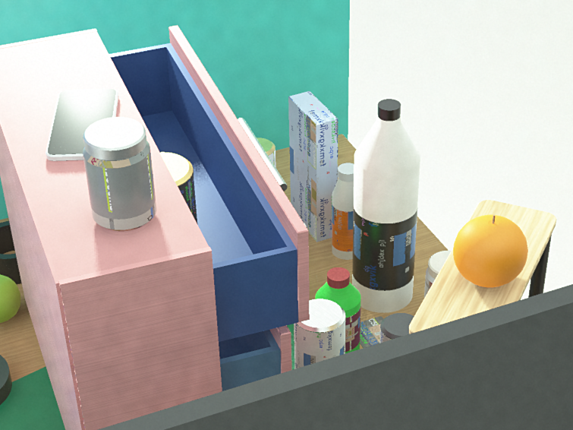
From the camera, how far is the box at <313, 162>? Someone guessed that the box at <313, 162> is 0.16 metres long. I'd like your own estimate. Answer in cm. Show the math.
True size ~ 22.2 cm
Edge pixels: (312, 94), (316, 241)
Size in the image = sqrt((316 - 312)**2 + (241 - 94)**2) = 147 px
Focal length ~ 1240 px
Depth = focal length * true size / size in the image = 1240 * 22.2 / 147 = 187.3 cm
